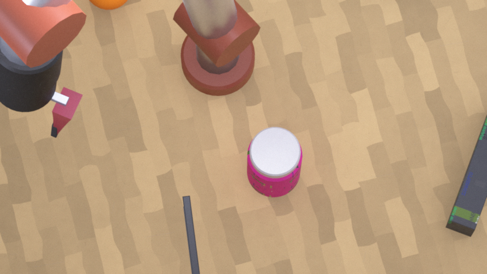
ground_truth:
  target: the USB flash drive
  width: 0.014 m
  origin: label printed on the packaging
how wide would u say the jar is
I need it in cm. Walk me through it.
Distance ≈ 225.2 cm
Edge pixels: (247, 162), (301, 162)
Size in the image = 301 - 247 = 54 px
Focal length ≈ 1760 px
Physical size = distance · size in the image / focal length = 225.2 · 54 / 1760 = 6.9 cm
